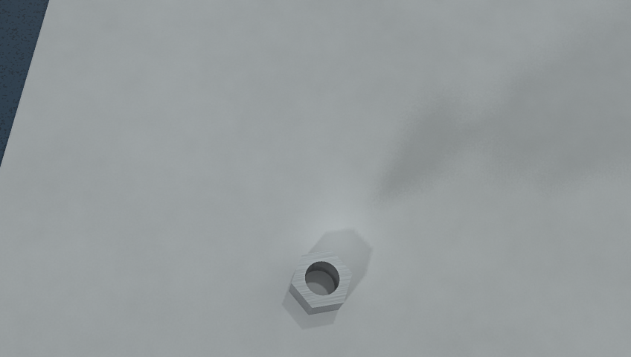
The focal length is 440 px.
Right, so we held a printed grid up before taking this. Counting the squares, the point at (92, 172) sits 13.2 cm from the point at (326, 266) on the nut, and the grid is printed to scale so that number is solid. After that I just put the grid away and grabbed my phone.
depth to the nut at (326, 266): 21.5 cm
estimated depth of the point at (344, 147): 26.3 cm
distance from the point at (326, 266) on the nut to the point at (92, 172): 13.2 cm
